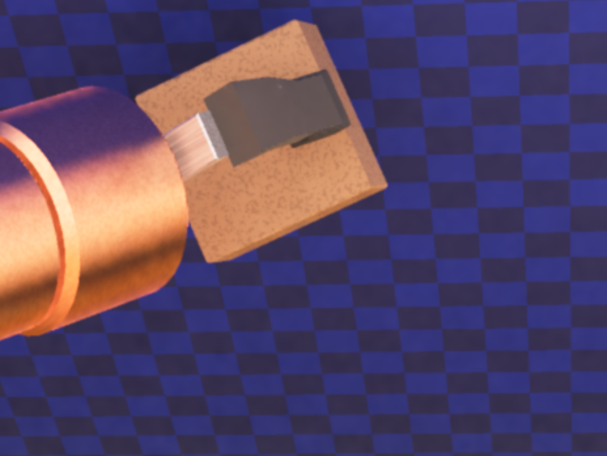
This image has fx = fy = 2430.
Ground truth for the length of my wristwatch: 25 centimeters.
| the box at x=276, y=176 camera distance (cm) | 82.8 |
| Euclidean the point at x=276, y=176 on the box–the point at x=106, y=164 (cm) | 9.1 |
